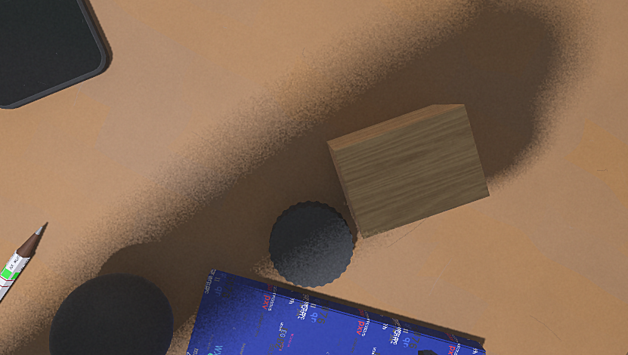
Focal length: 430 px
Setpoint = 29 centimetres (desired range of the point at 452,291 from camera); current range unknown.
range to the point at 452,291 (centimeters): 30
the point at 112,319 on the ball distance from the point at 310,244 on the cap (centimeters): 12
